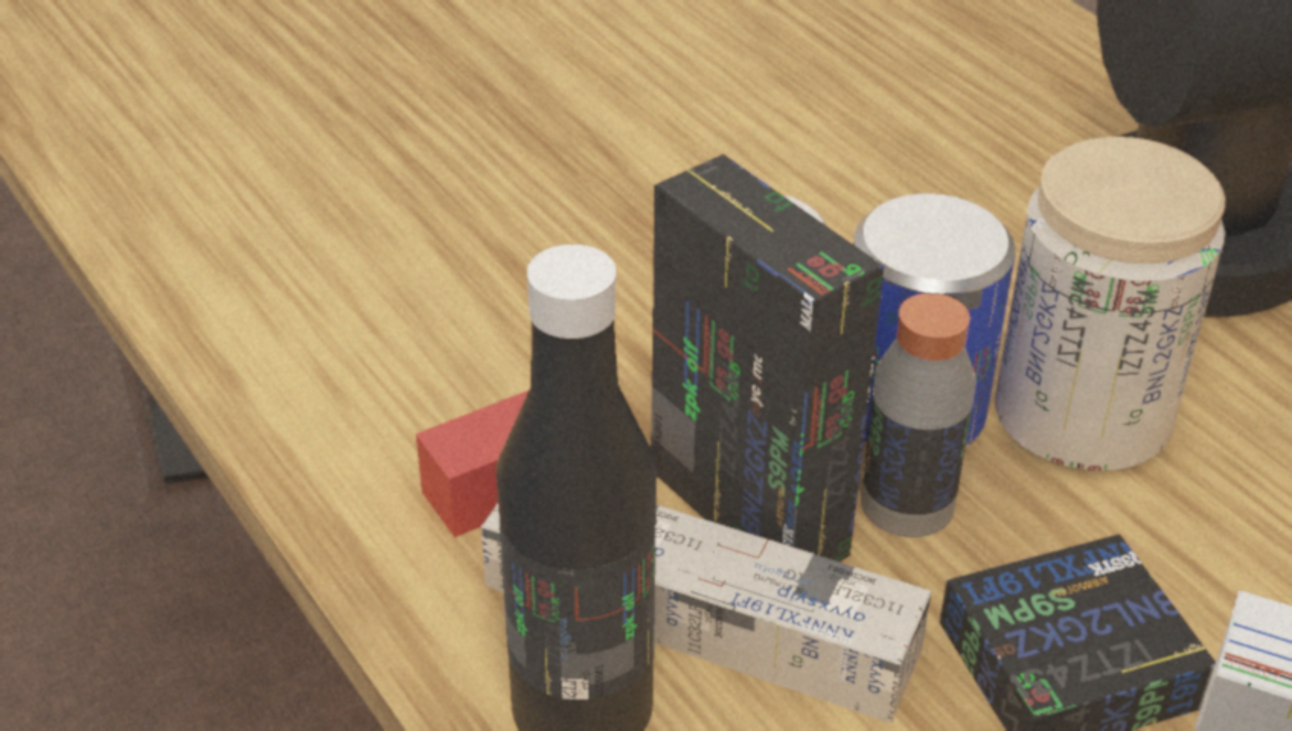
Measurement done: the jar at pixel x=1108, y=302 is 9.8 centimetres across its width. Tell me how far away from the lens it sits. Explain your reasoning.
Physical size = 9.8 cm (given)
Edges: (1015, 285), (1201, 322)
Size in the image = sqrt((1201 - 1015)^2 + (322 - 285)^2) = 190 px
Focal length ≈ 1830 px
Depth = focal length * physical size / size in the image = 1830 * 9.8 / 190 = 94.4 cm
